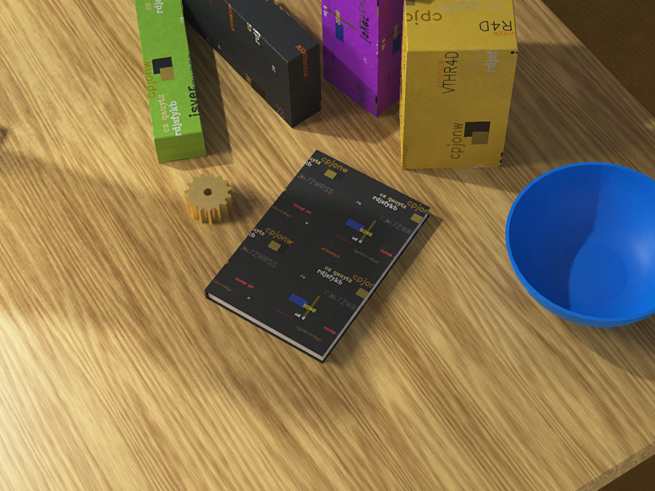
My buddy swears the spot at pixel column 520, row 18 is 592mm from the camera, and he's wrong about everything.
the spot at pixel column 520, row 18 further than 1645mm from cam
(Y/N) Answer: N
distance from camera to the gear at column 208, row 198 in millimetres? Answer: 1237mm
